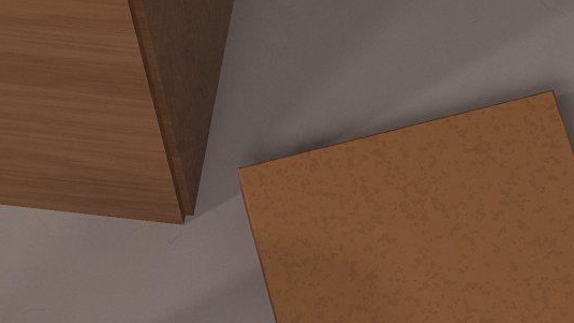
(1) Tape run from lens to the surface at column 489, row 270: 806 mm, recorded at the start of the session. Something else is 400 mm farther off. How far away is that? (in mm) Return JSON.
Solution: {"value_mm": 1206}
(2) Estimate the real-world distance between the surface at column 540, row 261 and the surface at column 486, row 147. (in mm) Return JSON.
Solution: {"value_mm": 48}
